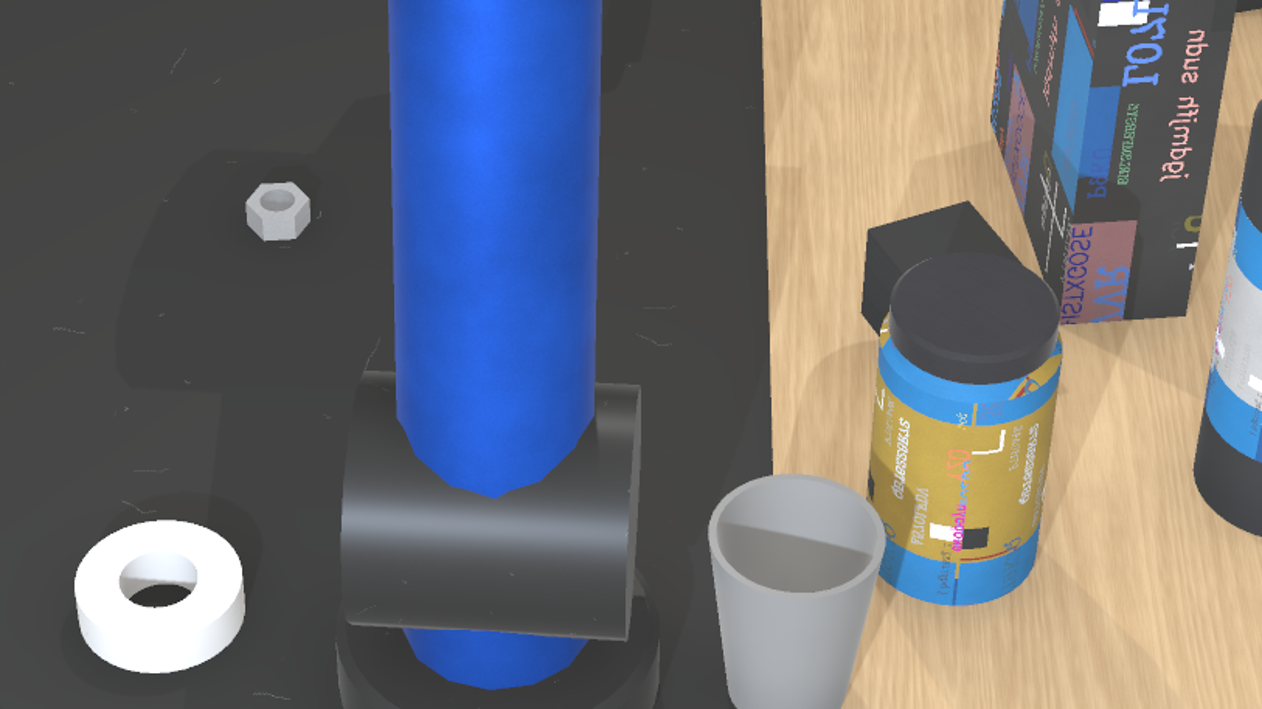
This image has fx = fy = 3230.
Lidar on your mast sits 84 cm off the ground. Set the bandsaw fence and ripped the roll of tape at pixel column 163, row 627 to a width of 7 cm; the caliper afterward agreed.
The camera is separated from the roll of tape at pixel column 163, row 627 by 134 cm.
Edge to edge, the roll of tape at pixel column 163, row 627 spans 7 cm.
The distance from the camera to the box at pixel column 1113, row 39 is 141 cm.
